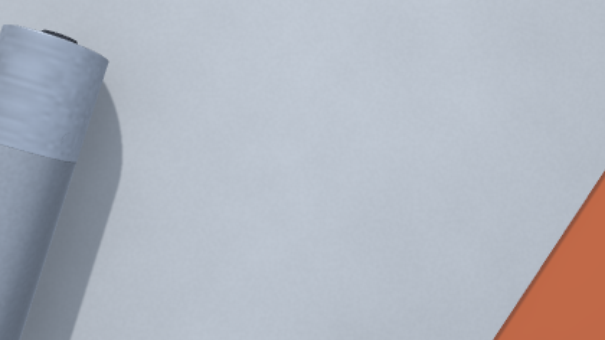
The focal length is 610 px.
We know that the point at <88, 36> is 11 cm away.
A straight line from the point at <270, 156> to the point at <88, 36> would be 3.9 cm long.
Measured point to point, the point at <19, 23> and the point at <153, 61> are 2.5 cm apart.
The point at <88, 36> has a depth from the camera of 11 cm.
